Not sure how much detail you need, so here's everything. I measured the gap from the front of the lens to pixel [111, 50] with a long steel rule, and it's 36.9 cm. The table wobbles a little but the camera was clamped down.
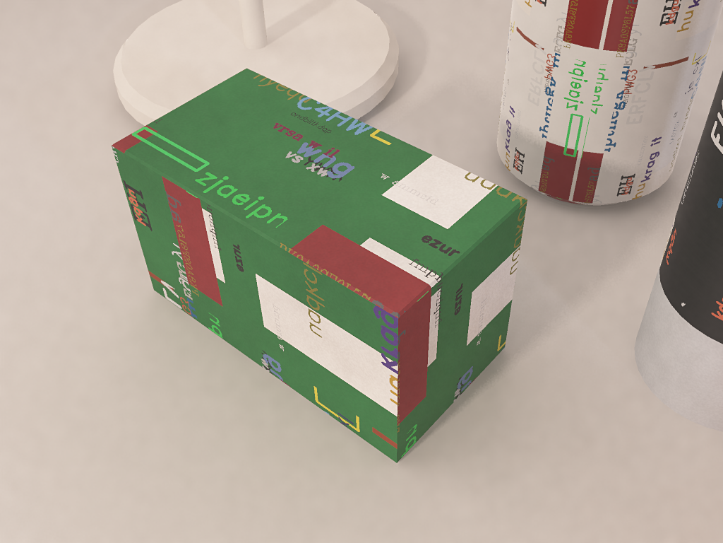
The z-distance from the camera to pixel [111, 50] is 36.9 cm.
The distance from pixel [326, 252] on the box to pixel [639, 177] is 13.5 cm.
